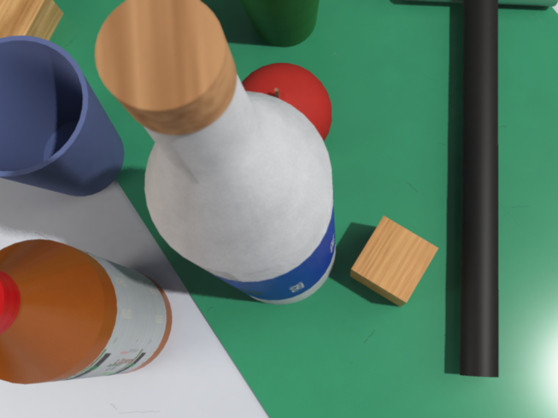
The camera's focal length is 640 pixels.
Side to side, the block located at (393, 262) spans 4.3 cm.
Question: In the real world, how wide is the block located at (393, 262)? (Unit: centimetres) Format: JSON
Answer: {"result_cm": 4.3}

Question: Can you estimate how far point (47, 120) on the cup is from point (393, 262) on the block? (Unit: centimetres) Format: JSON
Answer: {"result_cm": 28.1}

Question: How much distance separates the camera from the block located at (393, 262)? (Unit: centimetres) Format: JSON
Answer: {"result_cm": 43.9}

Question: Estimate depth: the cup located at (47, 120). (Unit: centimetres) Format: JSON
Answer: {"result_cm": 48.5}

